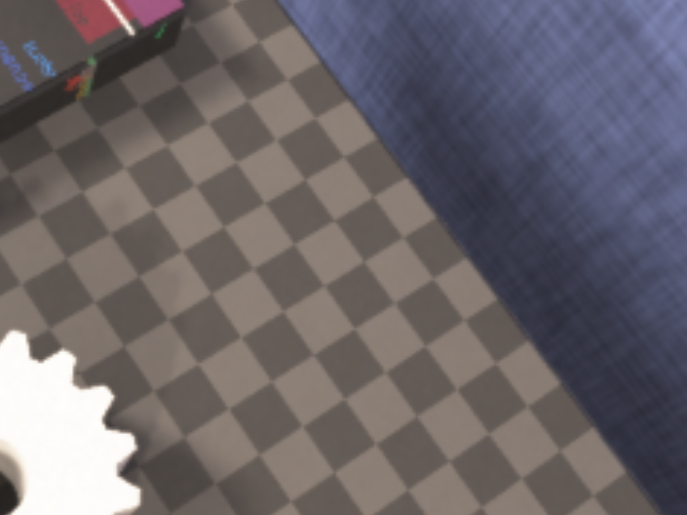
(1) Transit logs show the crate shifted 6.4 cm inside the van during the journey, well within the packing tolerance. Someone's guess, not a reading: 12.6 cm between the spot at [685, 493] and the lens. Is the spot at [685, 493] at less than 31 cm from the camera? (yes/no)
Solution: no
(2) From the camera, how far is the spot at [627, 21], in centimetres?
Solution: 39
